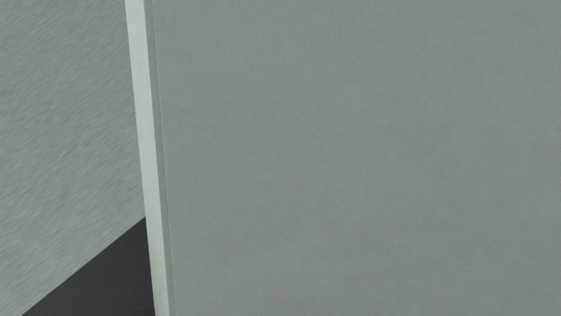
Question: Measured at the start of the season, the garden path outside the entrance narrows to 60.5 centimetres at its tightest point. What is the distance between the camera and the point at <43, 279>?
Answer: 248.8 centimetres

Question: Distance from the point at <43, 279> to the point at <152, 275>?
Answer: 122.1 centimetres

